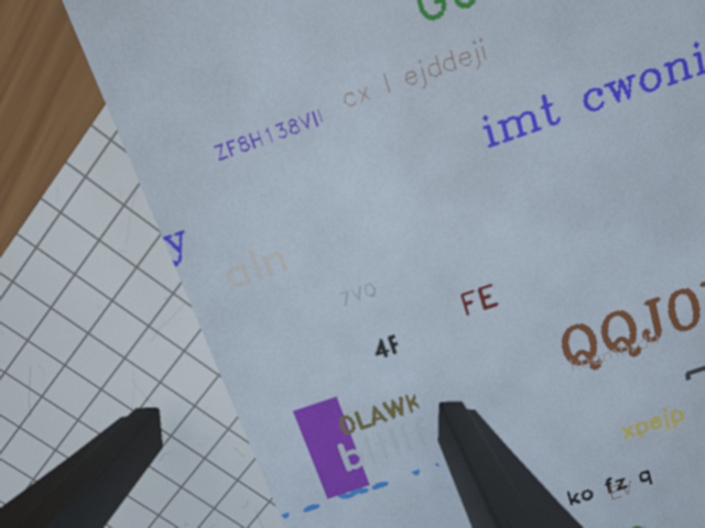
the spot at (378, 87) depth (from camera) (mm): 101
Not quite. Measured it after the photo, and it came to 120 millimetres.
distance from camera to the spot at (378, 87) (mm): 120
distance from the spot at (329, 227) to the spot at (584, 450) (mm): 119
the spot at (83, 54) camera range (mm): 117
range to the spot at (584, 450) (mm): 141
